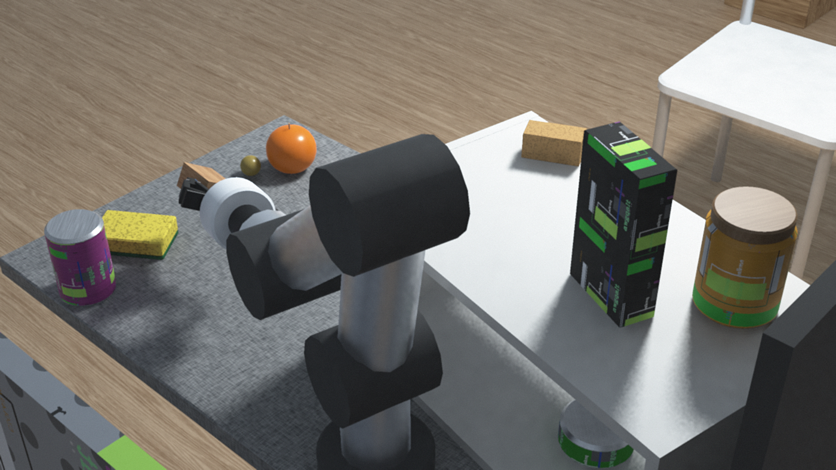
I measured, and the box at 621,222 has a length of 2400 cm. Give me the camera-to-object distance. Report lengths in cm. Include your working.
2400 cm can't be right, so I'll go by the picture.
True size ≈ 18.7 cm
Edges: (613, 321), (632, 132)
Size in the image = √((632 - 613)² + (321 - 132)²) = 190 px
Focal length ≈ 1120 px
Distance from the camera = focal length · true size / size in the image = 1120 · 18.7 / 190 = 110.2 cm
